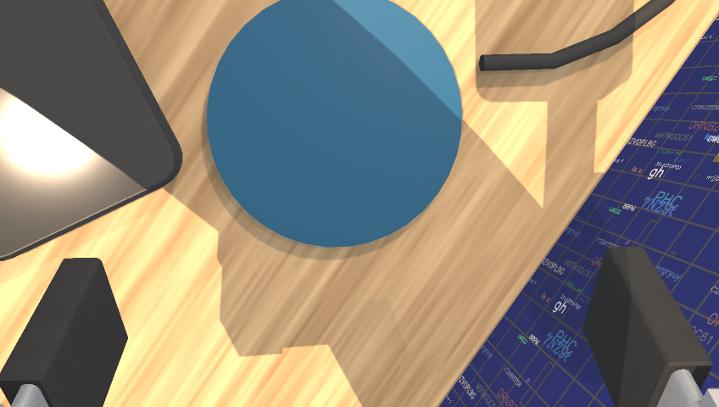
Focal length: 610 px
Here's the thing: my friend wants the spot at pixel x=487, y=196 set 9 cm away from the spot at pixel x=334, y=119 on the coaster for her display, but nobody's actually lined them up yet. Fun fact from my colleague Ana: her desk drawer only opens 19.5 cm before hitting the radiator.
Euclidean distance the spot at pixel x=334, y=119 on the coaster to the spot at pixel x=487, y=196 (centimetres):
6.5
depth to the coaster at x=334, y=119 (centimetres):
21.2
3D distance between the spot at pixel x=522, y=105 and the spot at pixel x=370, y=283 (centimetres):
8.6
